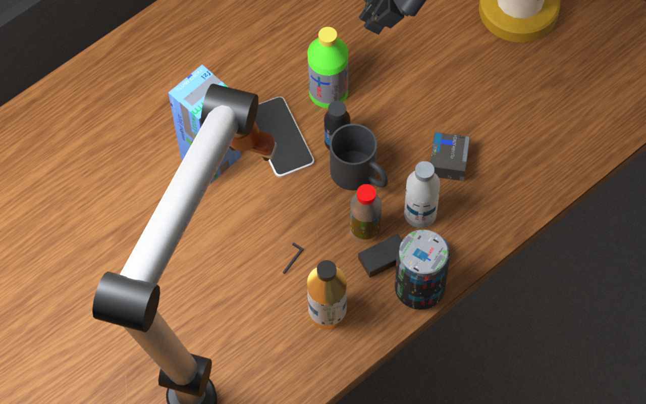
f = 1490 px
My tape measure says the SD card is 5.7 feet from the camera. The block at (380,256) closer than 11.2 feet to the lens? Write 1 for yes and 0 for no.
1
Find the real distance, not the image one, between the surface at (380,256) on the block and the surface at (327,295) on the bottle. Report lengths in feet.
0.6 feet.
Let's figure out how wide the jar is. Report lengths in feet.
0.3 feet.
